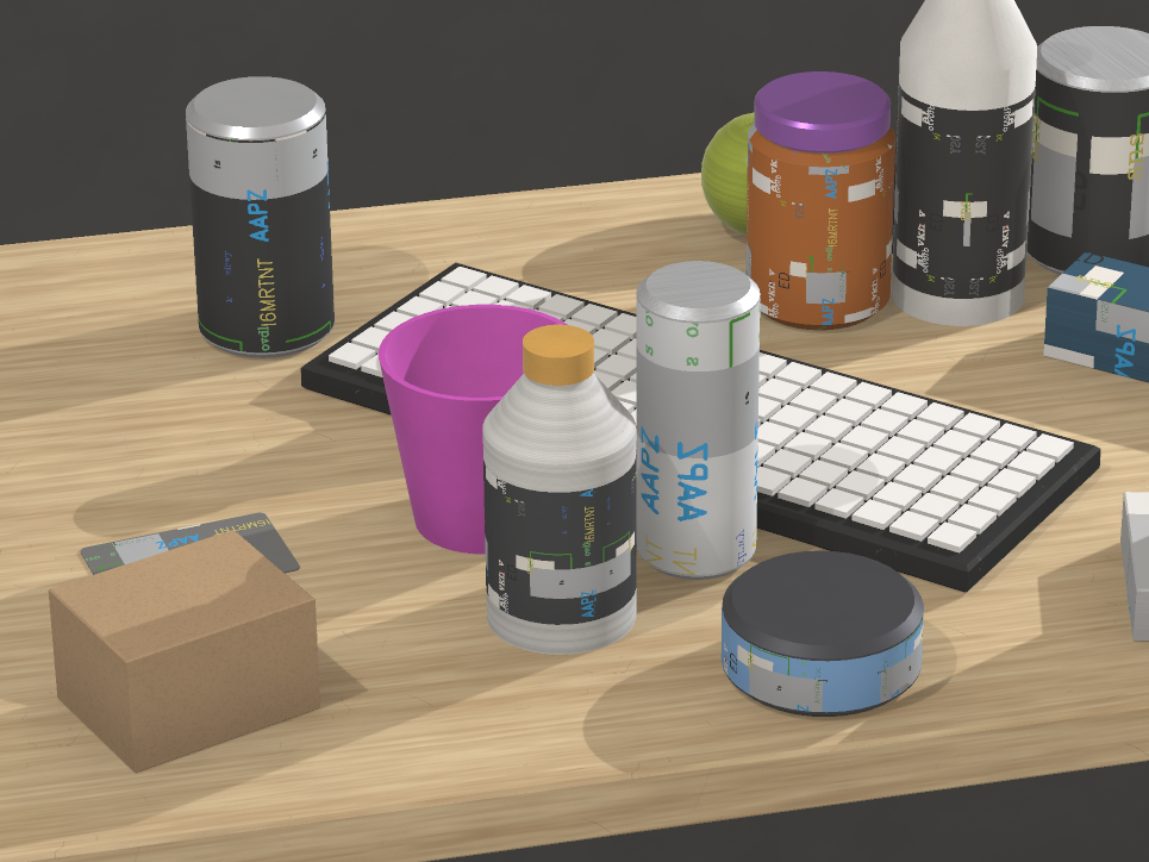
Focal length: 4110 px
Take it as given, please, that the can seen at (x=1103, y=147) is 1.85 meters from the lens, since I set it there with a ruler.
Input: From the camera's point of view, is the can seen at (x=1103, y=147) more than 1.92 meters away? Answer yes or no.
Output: No
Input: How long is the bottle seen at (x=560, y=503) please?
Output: 0.13 meters
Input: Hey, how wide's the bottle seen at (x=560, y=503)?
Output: 0.06 meters
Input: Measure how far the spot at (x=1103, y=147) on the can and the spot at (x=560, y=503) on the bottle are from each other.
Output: 0.4 meters
